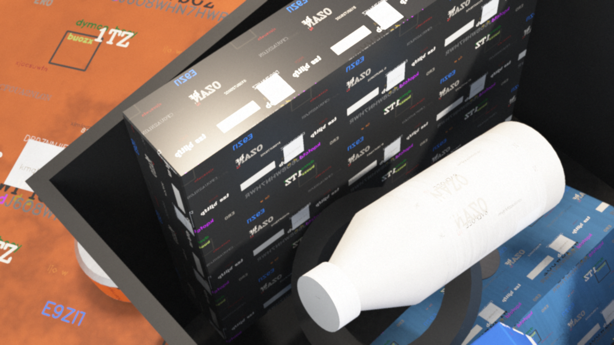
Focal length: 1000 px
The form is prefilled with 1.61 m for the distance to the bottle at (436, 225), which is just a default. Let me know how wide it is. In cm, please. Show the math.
Distance from the camera ≈ 48.8 cm
Opposite edges: (400, 185), (459, 274)
Span in pixels = √((459 − 400)² + (274 − 185)²) = 107 px
Physical span = distance from the camera × span in pixels / focal length = 48.8 × 107 / 1000 = 5.2 cm
